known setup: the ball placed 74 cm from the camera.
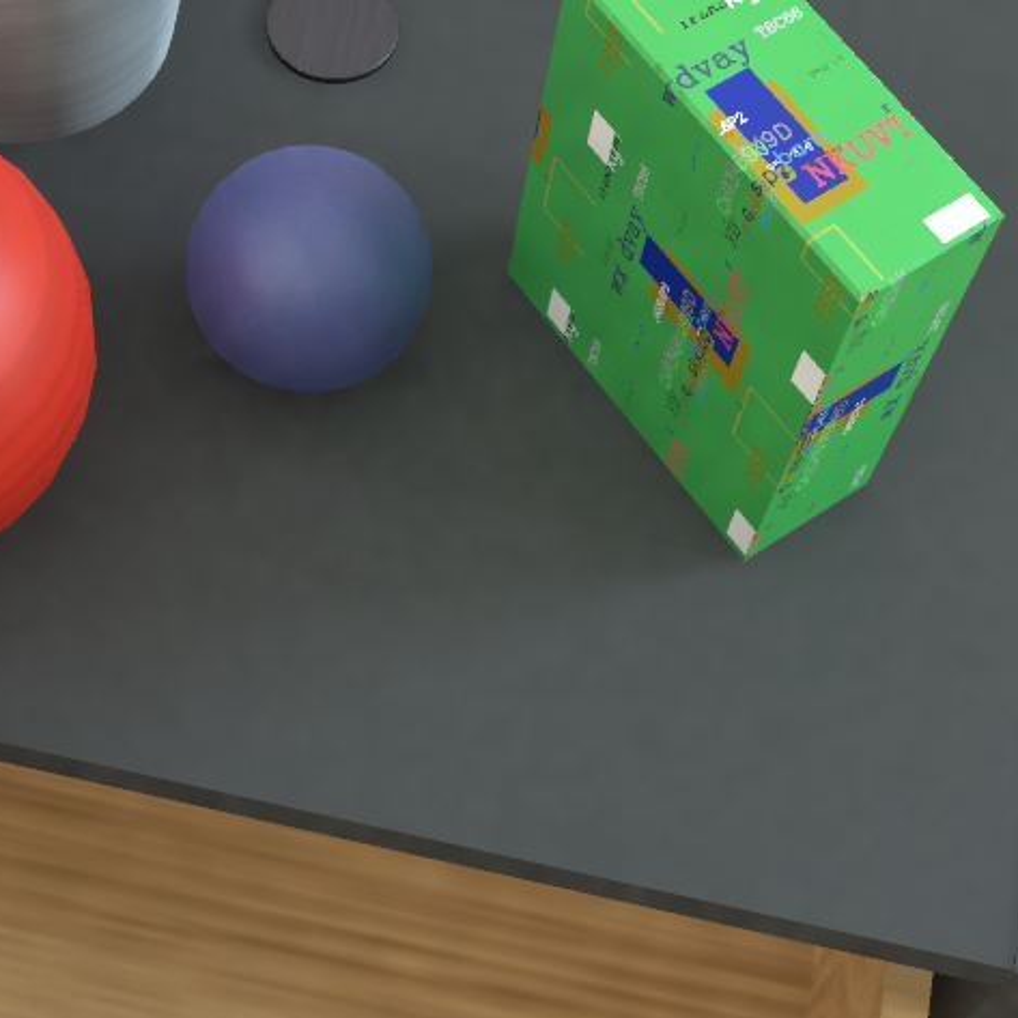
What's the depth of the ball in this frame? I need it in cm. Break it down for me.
Depth = 74.0 cm (given)
No estimate is needed, so the answer is 74.0 cm.
